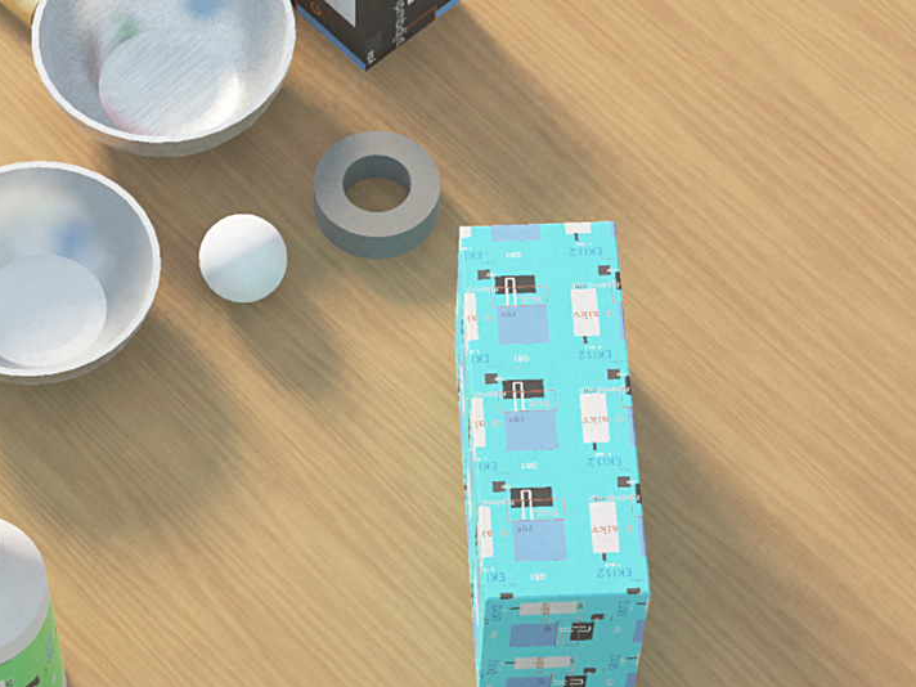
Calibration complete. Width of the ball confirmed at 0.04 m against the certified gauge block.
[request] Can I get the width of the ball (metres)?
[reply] 0.04 m
